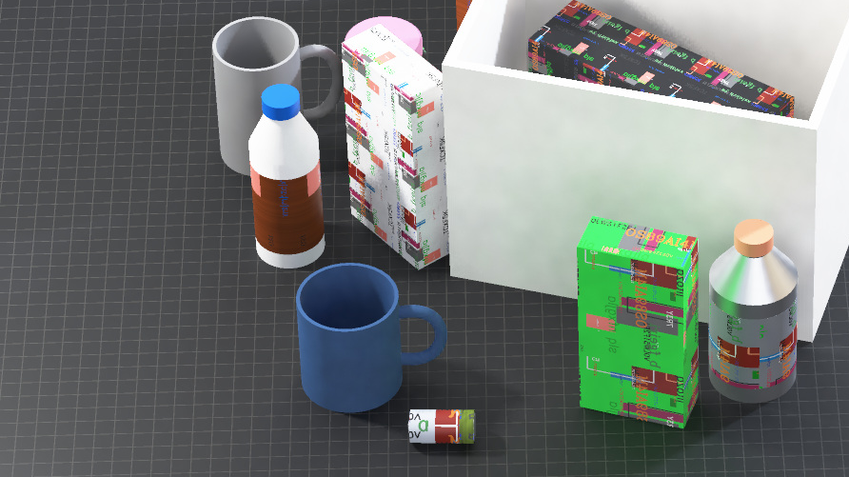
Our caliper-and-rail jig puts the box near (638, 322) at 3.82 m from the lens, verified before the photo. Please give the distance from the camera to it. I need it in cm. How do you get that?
Distance = 382.0 cm (from the question)
No estimate is needed, so the answer is 382.0 cm.
